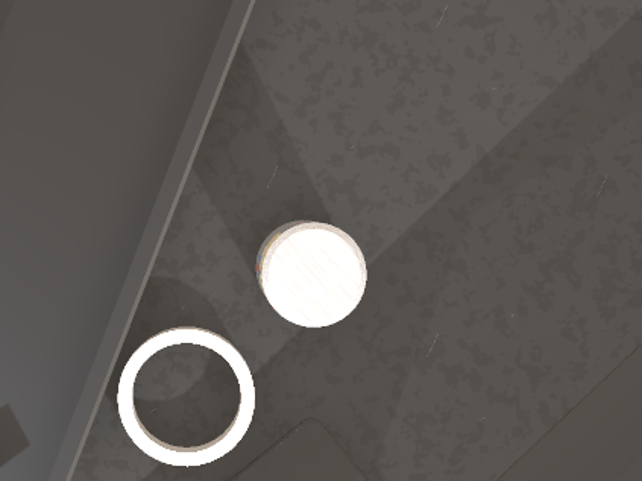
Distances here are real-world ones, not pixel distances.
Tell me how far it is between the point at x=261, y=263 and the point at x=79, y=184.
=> 16.6 cm
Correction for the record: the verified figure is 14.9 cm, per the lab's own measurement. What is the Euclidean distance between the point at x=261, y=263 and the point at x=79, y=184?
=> 14.9 cm
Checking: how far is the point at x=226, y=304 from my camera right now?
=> 101.8 cm
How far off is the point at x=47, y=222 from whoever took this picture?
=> 100.5 cm
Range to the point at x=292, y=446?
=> 101.5 cm
